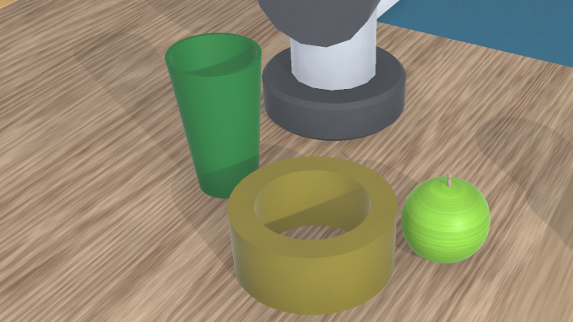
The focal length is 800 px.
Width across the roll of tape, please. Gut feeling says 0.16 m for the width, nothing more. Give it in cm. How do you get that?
Distance from the camera ≈ 50.7 cm
Edges: (231, 235), (395, 235)
Span in the image = 395 - 231 = 164 px
True span = distance from the camera × span in the image / focal length = 50.7 × 164 / 800 = 10.4 cm
